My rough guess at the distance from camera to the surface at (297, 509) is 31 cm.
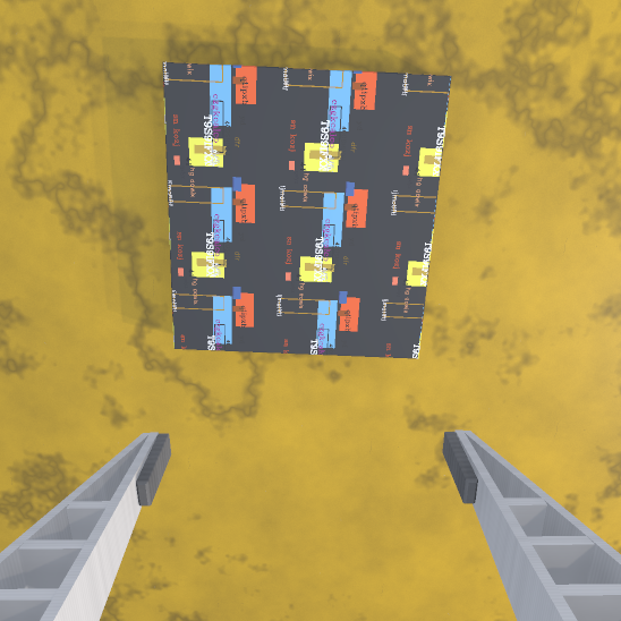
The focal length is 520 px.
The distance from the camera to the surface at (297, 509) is 47.5 cm.
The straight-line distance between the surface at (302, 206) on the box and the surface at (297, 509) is 27.7 cm.
